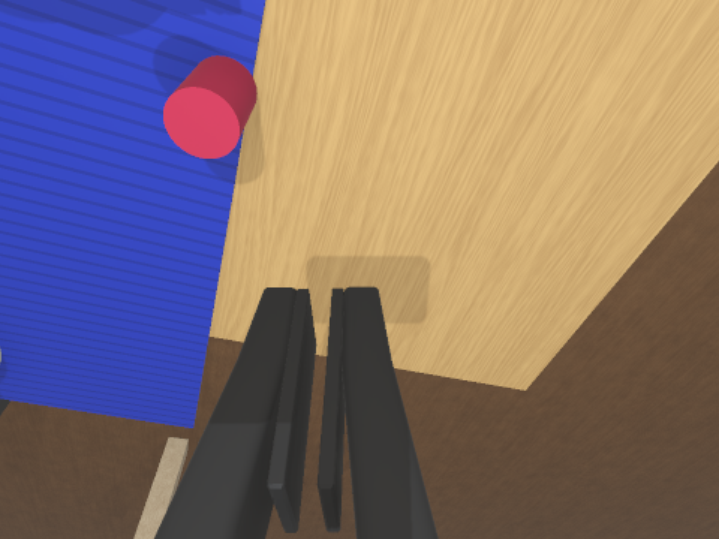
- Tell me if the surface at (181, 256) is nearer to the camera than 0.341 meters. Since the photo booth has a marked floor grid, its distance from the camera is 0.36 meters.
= nope
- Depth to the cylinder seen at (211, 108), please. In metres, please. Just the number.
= 0.232
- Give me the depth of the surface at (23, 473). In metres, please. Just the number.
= 2.473
